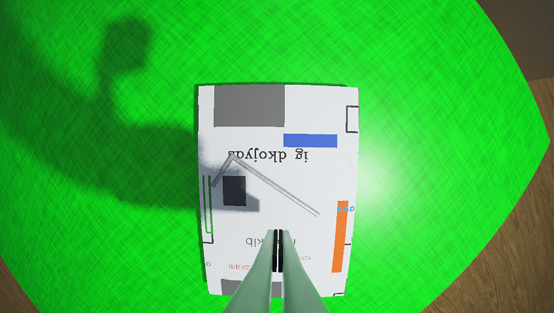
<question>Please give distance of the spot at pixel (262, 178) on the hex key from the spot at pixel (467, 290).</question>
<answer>roughly 67.4 inches</answer>
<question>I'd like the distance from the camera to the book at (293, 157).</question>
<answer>The book at (293, 157) sits about 7.3 inches away.</answer>
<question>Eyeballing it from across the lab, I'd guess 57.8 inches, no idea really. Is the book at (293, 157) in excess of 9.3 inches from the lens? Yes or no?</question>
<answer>No.</answer>
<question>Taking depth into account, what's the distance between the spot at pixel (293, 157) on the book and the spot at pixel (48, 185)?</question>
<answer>Roughly 11.2 inches in a straight line.</answer>
